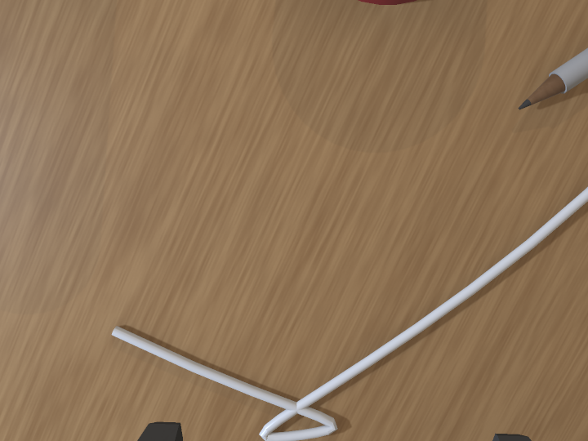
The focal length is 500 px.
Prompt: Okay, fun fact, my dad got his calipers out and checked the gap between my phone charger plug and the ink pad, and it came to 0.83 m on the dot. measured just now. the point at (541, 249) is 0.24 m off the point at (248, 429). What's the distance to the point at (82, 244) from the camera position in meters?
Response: about 0.338 m

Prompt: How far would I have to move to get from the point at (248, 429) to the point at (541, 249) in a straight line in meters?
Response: 0.24 m

